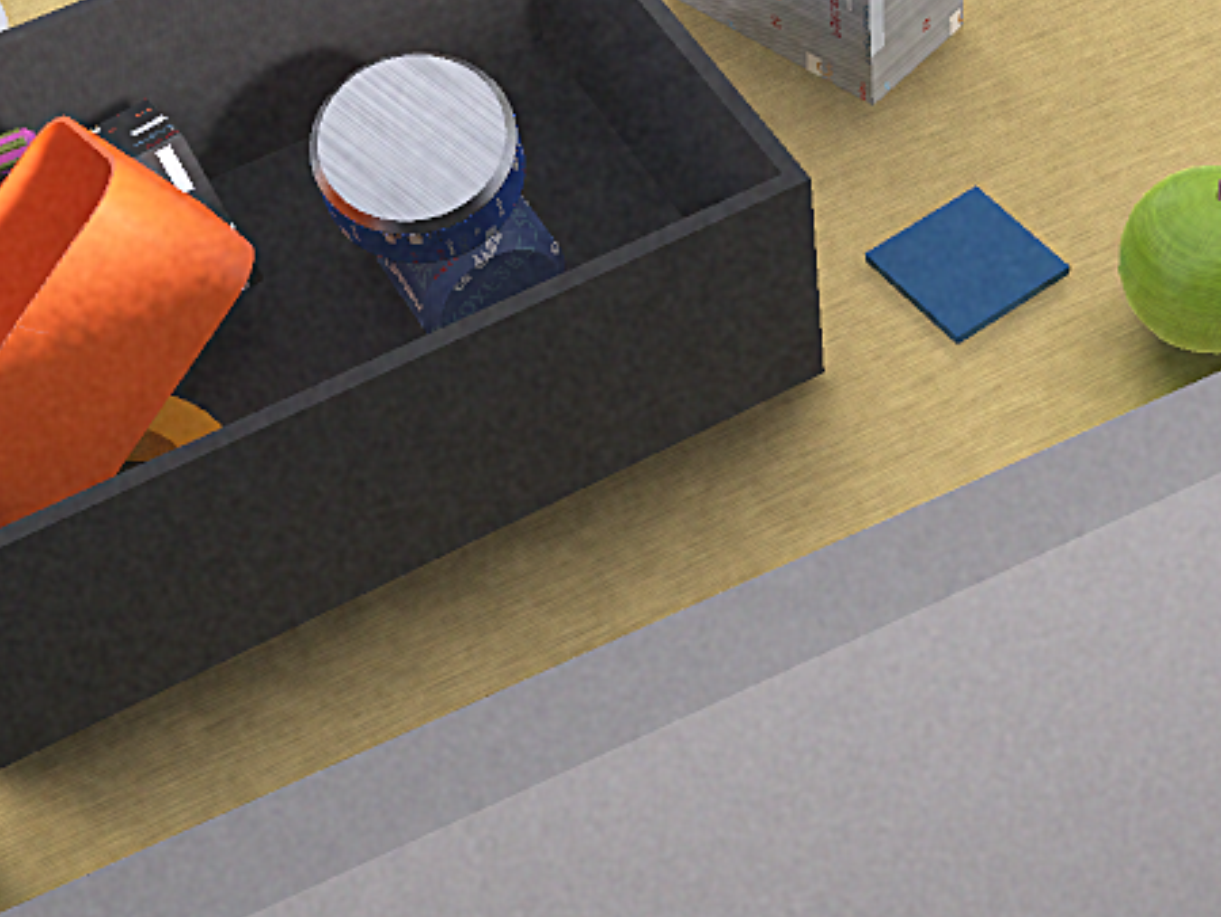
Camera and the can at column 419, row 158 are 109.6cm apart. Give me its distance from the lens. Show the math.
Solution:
Distance from the camera = 109.6 cm (as stated)
So the depth is 109.6 cm.
